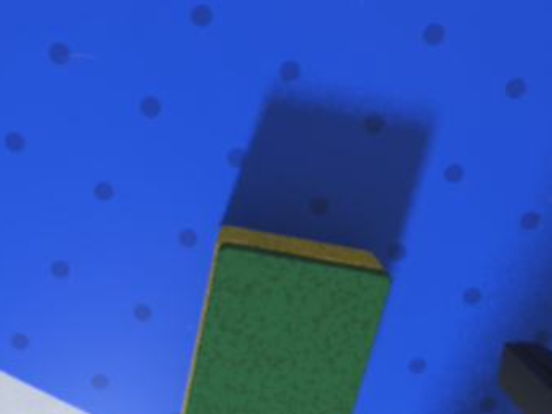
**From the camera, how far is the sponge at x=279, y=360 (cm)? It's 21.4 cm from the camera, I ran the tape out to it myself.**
21.4

